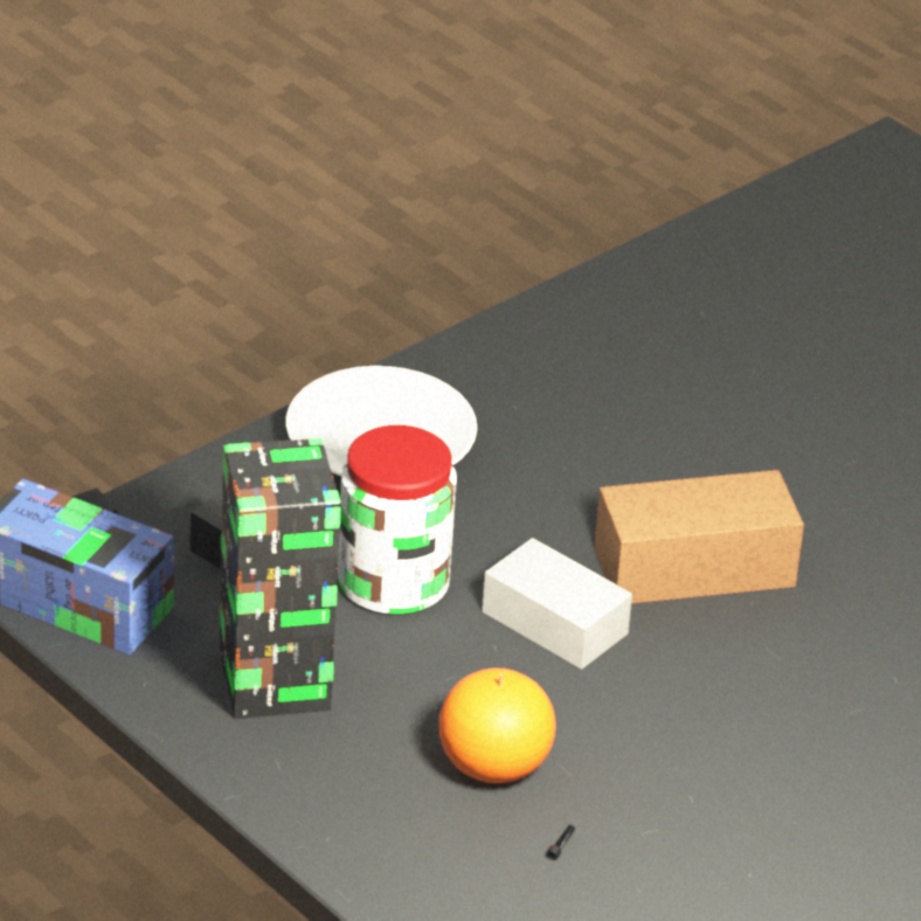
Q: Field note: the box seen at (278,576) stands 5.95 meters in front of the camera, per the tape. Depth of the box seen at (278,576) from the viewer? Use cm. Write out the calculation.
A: Distance from the camera ≈ 595.0 cm (as stated)
There's nothing to calculate: the depth is 595.0 cm.
